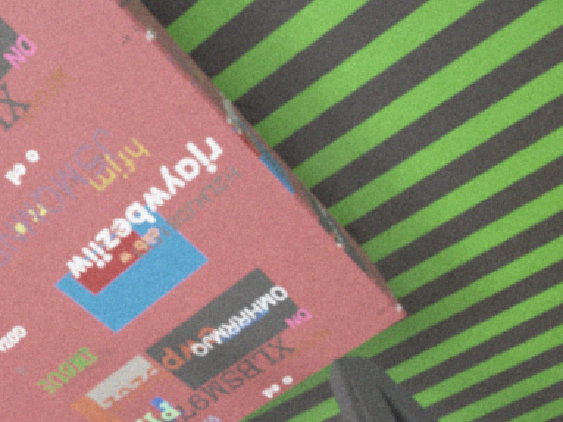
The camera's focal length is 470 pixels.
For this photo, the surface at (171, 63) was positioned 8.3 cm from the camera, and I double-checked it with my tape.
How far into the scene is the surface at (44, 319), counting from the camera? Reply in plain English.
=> The surface at (44, 319) is at a depth of 10.2 cm.
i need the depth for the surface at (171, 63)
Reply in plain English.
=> Along the camera's viewing axis, the surface at (171, 63) is 8.3 cm out.
